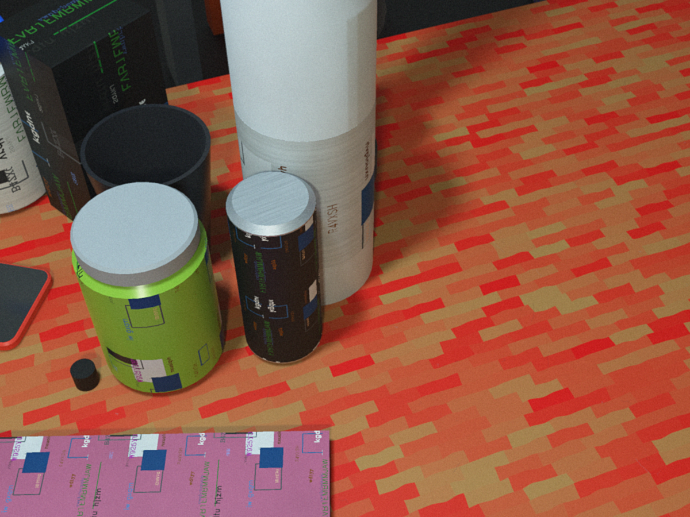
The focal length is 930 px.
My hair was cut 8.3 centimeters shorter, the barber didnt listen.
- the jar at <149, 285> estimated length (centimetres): 13.8
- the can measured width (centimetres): 5.1
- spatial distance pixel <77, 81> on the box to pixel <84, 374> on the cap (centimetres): 19.1
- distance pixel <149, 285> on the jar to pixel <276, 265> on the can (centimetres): 7.5
